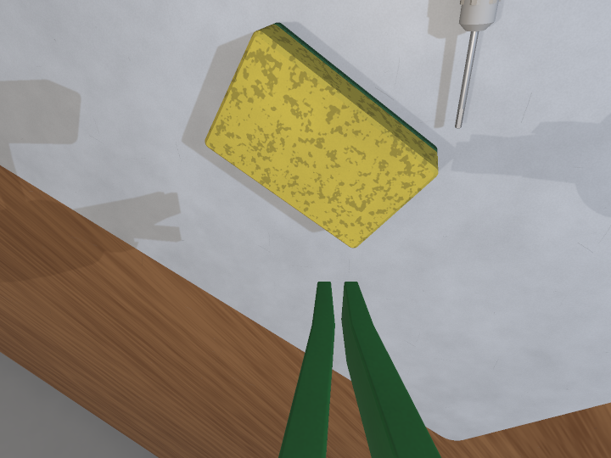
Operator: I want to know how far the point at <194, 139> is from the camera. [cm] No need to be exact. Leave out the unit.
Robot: 24
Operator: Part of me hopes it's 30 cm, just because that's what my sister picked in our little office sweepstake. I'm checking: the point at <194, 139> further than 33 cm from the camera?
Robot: No
